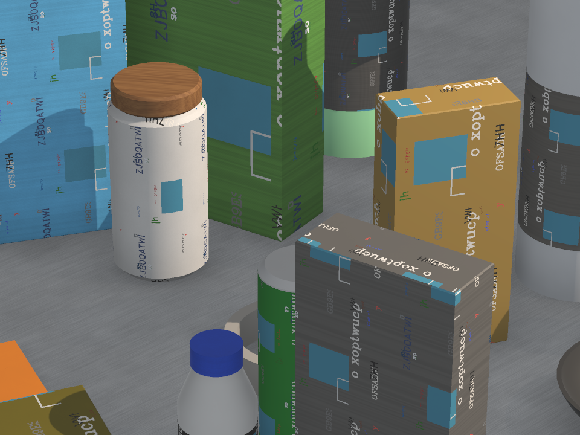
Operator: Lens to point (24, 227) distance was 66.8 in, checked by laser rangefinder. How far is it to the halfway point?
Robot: 33.4 in
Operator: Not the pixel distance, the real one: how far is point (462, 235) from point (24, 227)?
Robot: 14.6 in
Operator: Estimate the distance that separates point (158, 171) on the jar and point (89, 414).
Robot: 9.2 in
